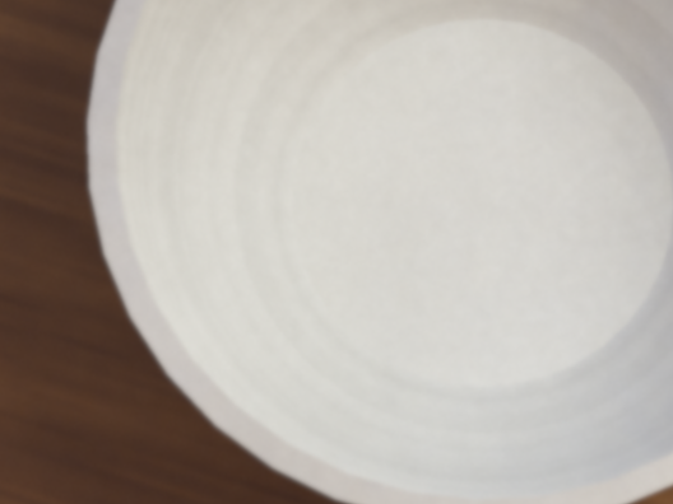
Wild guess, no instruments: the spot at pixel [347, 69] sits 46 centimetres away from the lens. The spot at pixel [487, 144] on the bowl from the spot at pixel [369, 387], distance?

Roughly 3.3 centimetres.

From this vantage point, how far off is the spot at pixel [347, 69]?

Roughly 42 centimetres.

